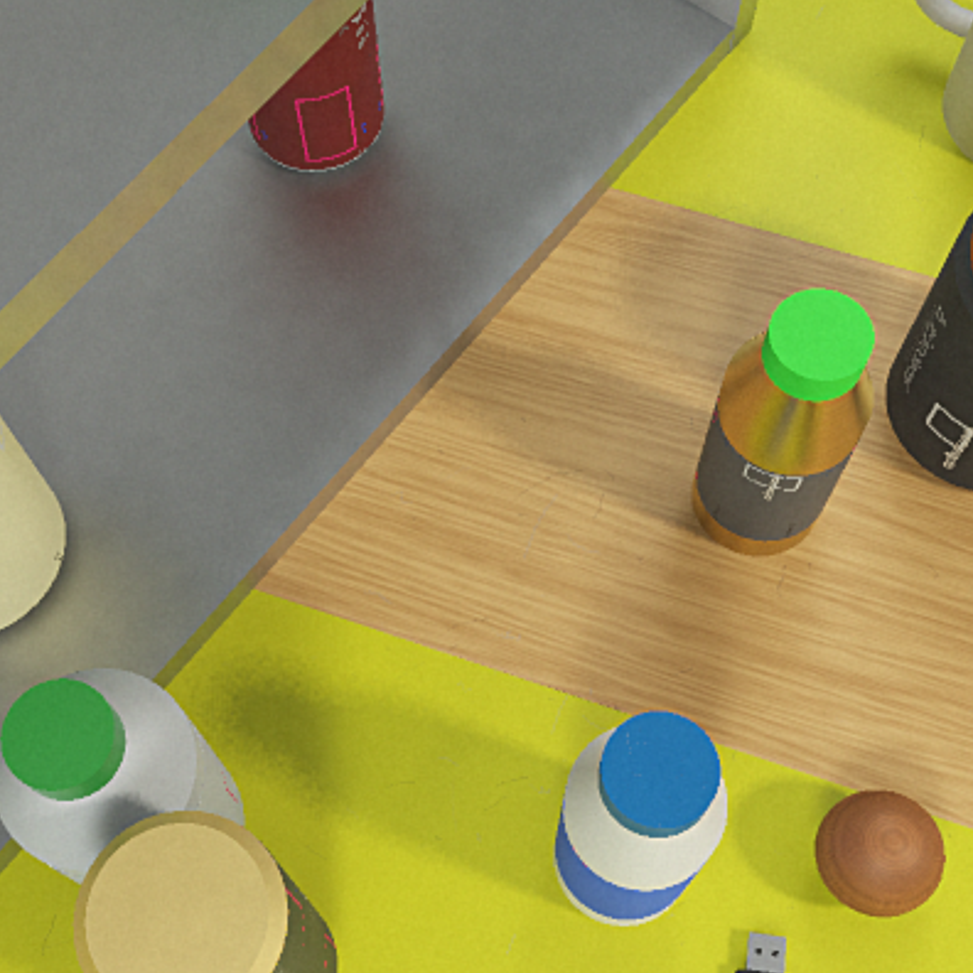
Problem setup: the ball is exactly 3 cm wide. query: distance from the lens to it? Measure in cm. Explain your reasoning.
Real size = 3.0 cm (your figure)
Edges: (834, 807), (926, 899)
Apparent size = √((926 − 834)² + (899 − 807)²) = 130 px
Focal length ≈ 1510 px
Distance from the camera = focal length × real size ÷ apparent size = 1510 × 3.0 ÷ 130 = 34.8 cm
